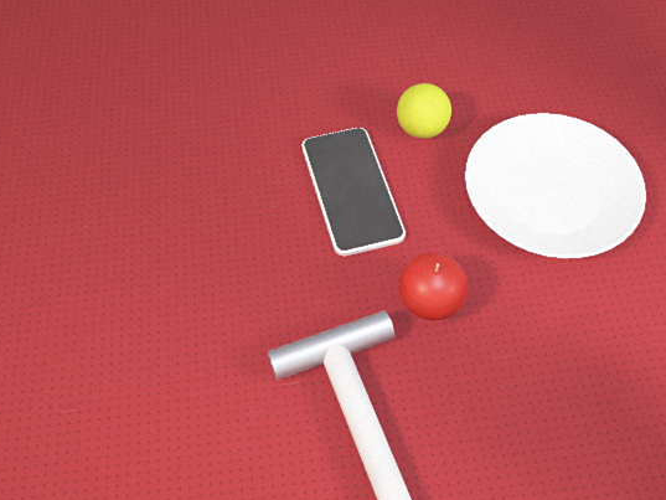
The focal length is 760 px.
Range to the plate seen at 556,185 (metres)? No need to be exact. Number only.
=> 0.77
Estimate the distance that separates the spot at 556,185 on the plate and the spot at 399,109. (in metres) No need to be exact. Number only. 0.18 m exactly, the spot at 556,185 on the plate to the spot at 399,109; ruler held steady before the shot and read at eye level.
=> 0.18
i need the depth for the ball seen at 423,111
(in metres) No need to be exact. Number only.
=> 0.77
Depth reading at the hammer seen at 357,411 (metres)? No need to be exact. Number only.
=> 0.63
